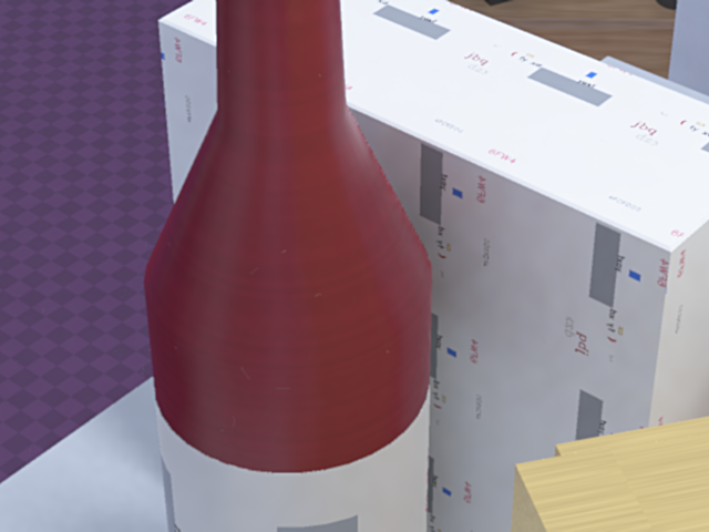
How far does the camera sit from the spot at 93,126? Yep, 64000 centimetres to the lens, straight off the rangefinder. Roughly 255.2 centimetres. The 64000 centimetres figure must have the wrong number or unit.
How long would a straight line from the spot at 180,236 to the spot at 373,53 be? The distance is about 9.7 centimetres.
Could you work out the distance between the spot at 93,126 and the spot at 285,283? They're about 215.7 centimetres apart.
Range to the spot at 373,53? The spot at 373,53 sits about 51.2 centimetres away.
